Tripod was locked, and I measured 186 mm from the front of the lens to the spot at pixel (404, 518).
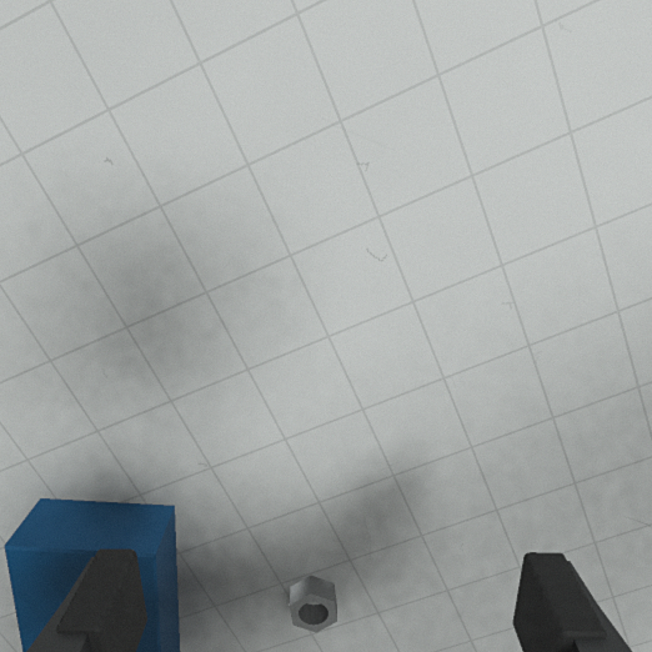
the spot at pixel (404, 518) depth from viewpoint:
186 mm.
